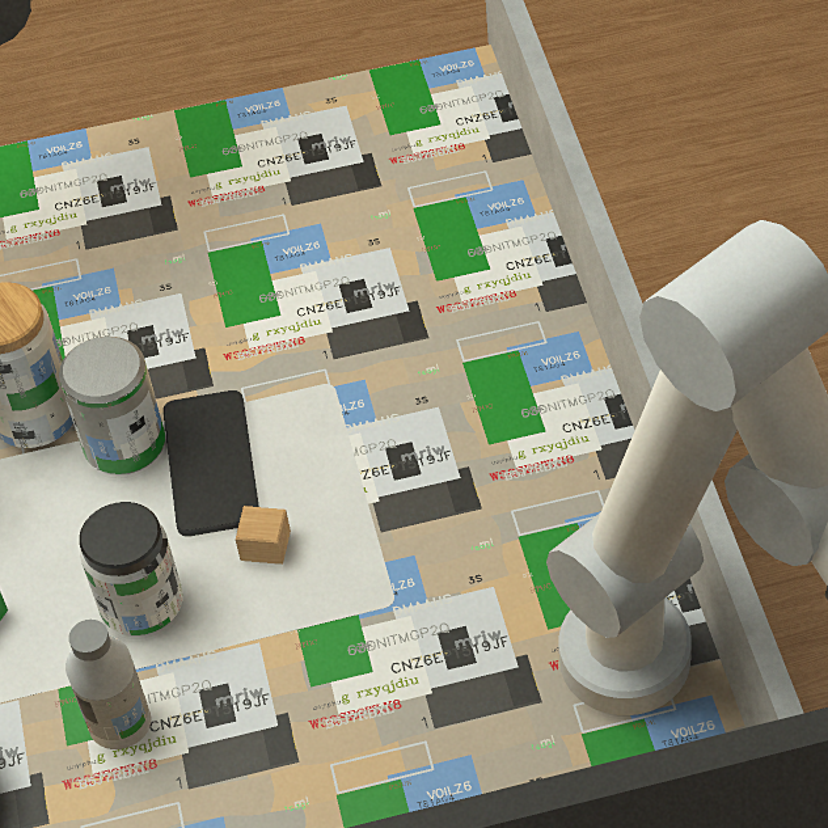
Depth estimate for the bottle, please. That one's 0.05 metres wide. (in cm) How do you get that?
Actual size = 5.0 cm, as given
Endpoints: (74, 695), (137, 672)
Size in the image = √((137 − 74)² + (695 − 672)²) = 67 px
Focal length ≈ 2180 px
Distance = focal length × actual size ÷ size in the image = 2180 × 5.0 ÷ 67 = 162.7 cm
